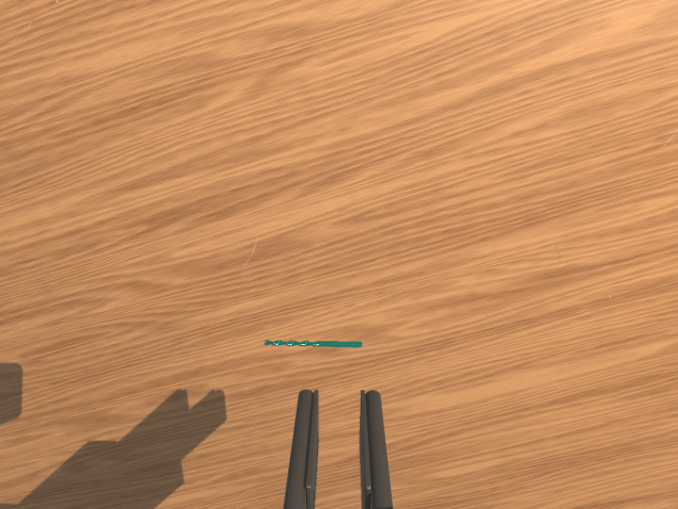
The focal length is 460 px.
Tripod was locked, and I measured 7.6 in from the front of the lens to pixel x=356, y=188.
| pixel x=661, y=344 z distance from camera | 9 in |
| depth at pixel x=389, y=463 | 10.2 in |
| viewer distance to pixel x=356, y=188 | 7.6 in |
